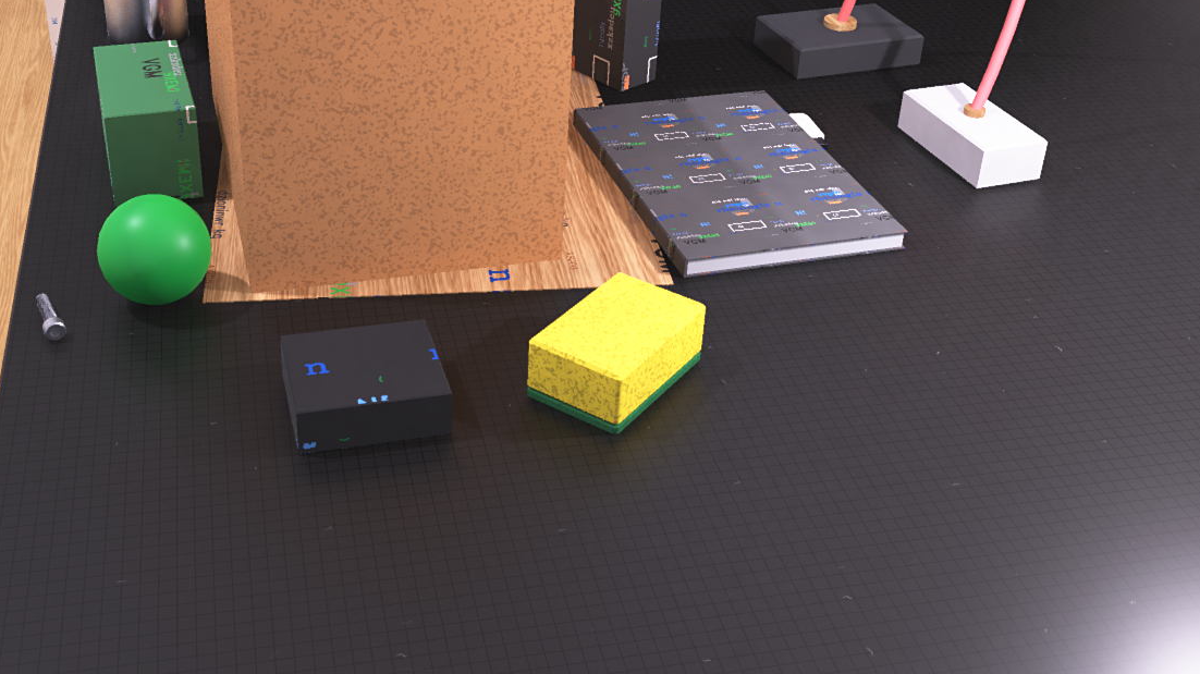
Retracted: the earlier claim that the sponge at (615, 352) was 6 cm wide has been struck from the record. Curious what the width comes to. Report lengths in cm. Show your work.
Depth: about 83.5 cm
Endpoints: (575, 305), (658, 397)
Apparent size = sqrt((658 - 575)^2 + (397 - 305)^2) = 124 px
Focal length: about 1480 px
Real size = depth * apparent size / focal length = 83.5 * 124 / 1480 = 7.0 cm
